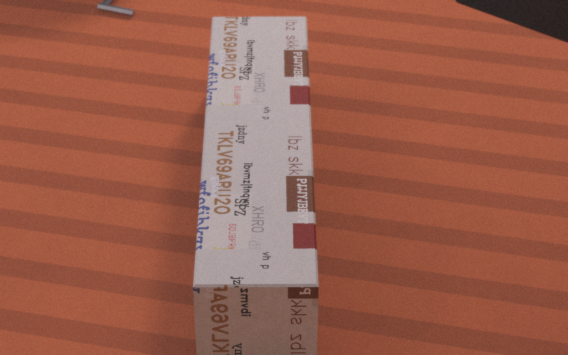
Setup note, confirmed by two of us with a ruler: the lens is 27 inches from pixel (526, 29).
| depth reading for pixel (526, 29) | 27 inches |
